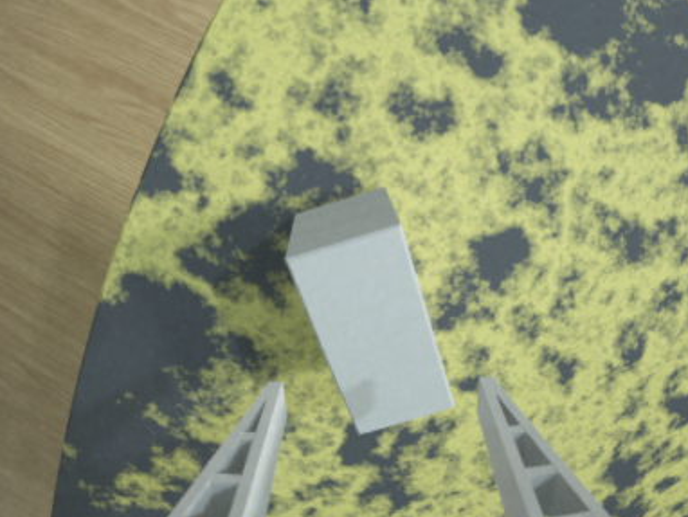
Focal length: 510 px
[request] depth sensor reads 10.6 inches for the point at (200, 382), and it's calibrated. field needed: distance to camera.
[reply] Based on your figure, 10.6 inches.
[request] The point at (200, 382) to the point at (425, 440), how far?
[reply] It comes to 5.3 inches.
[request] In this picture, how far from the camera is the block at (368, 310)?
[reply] That's 7.4 inches.
